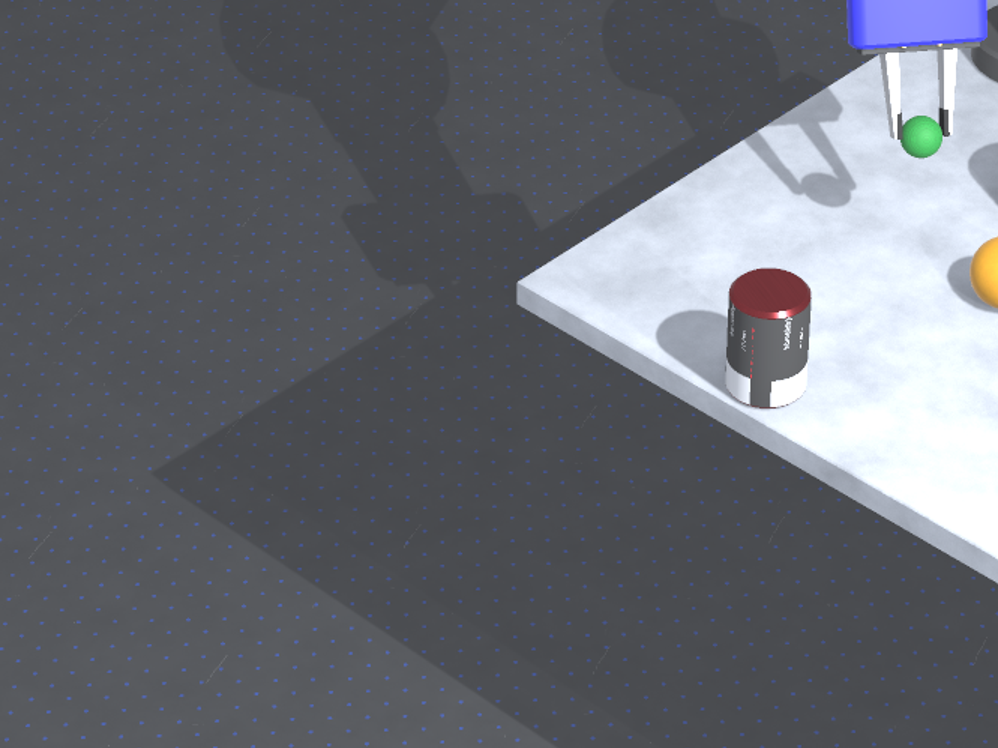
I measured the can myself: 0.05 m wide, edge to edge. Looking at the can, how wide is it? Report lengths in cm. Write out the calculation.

True size = 5.0 cm (from the question)
There's nothing to calculate: the width is 5.0 cm.
